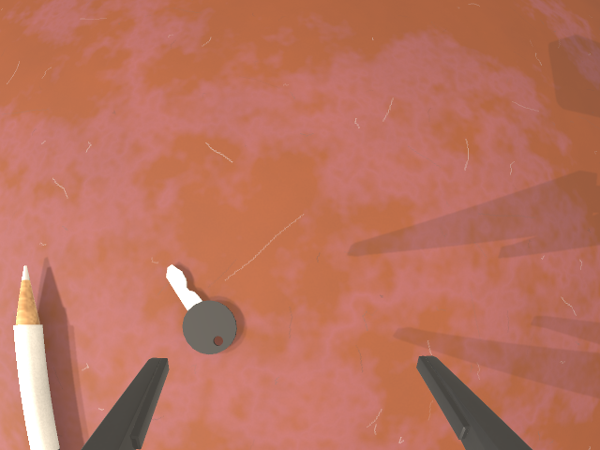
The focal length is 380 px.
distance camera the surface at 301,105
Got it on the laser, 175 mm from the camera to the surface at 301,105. I'll go with the given 175 mm.
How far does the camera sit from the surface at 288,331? 150 mm from the camera.
